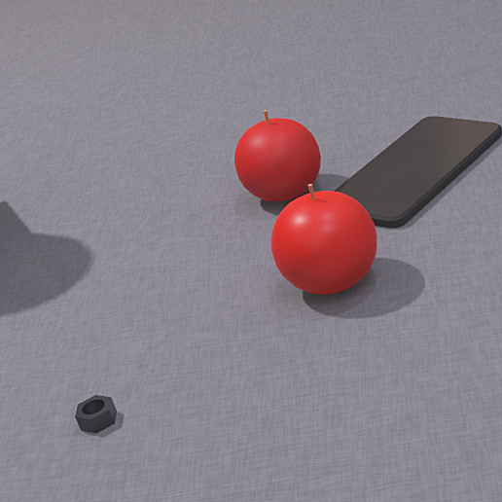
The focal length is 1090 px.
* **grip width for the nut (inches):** 0.8
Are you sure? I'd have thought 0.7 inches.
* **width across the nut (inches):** 0.8
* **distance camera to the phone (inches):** 30.5
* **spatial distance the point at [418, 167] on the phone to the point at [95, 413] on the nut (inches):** 11.8
